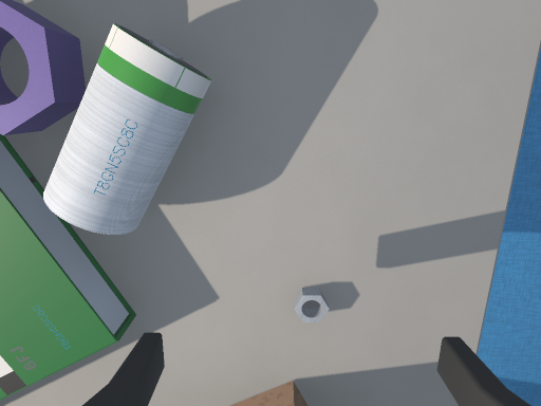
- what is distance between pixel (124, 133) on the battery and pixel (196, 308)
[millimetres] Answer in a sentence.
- Measured point to point, pixel (124, 133) on the battery and pixel (196, 308) are 86 mm apart.
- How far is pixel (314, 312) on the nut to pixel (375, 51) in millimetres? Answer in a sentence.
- Going straight from pixel (314, 312) on the nut to pixel (375, 51) covers 107 mm.
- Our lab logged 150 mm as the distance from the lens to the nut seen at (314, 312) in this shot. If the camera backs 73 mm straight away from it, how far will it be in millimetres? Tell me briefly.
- That would be 223 mm.
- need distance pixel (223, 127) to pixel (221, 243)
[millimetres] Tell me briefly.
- The distance from pixel (223, 127) to pixel (221, 243) is 47 mm.
